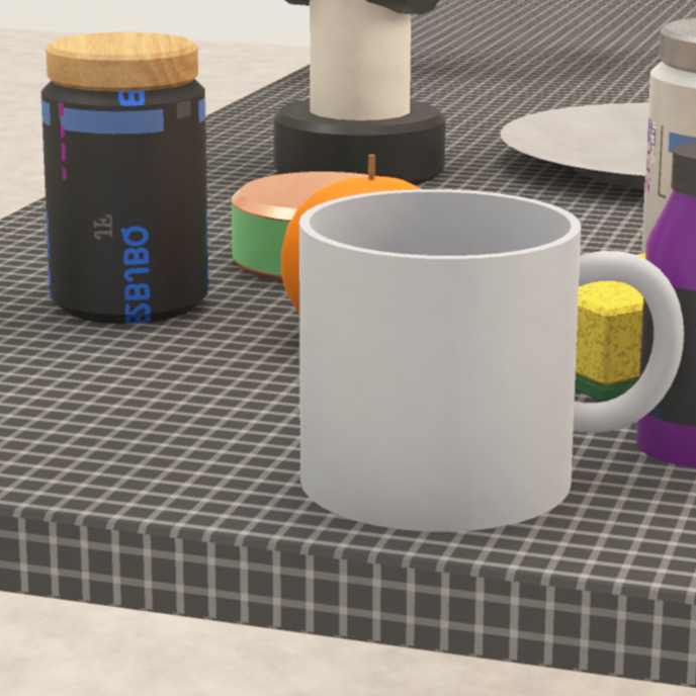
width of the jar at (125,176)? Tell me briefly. About 67 mm.
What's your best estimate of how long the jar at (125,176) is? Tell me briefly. About 122 mm.
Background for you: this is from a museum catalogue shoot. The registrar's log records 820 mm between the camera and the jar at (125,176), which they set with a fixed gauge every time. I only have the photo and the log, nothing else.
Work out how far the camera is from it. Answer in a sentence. I'll go with the given 820 mm.
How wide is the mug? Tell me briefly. 126 mm
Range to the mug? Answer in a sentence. The depth is 619 mm.
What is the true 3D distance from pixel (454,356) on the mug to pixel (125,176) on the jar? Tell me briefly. 249 mm
